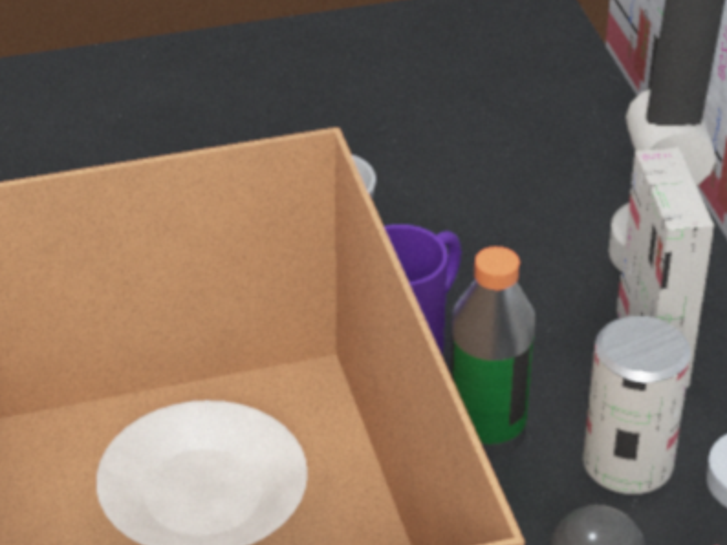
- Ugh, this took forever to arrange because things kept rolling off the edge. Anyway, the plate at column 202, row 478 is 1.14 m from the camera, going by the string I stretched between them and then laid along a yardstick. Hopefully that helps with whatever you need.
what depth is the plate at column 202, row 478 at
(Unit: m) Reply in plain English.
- According to the information above, 1.14 m.
